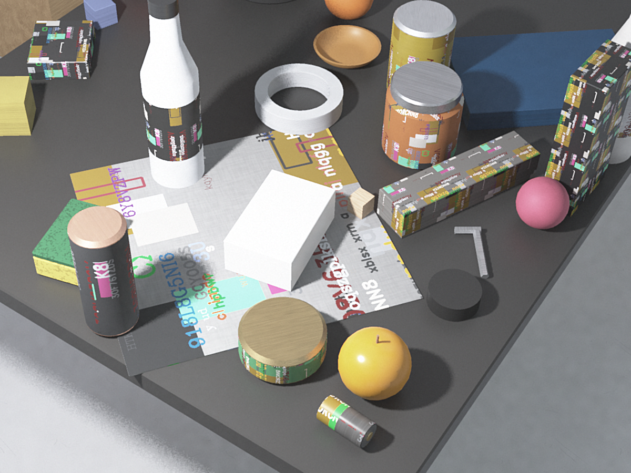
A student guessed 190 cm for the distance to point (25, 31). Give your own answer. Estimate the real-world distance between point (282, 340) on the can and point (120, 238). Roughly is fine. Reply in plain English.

Roughly 18 cm in a straight line.

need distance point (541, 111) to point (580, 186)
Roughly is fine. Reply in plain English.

Somewhere around 15 cm.

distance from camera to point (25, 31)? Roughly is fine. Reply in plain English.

232 cm or so.

